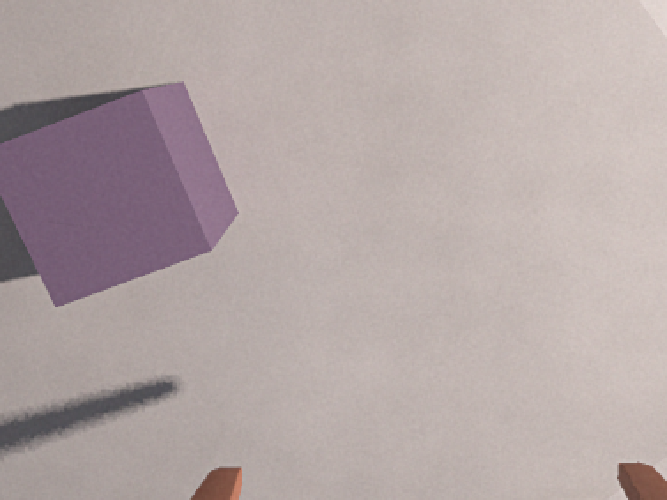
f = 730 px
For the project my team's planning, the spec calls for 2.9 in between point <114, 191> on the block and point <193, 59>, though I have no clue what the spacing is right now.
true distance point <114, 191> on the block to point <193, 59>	2.1 in
